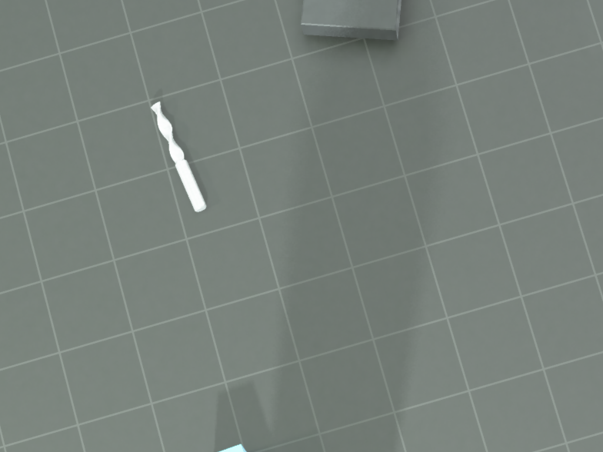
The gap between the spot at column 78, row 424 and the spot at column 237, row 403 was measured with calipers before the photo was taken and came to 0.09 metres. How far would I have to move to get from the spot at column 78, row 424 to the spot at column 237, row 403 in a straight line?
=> I get 0.09 metres.
